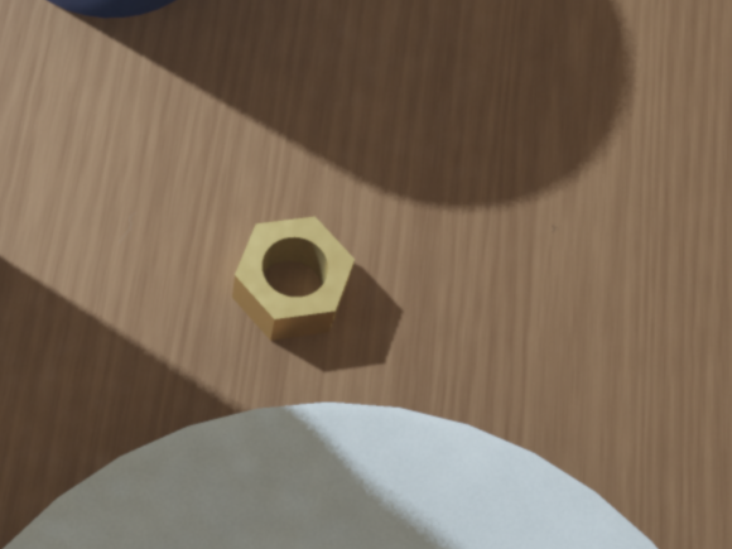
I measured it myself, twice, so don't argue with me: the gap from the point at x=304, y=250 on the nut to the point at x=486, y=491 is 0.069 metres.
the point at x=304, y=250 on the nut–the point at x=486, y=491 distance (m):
0.069
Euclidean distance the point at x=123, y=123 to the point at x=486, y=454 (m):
0.118
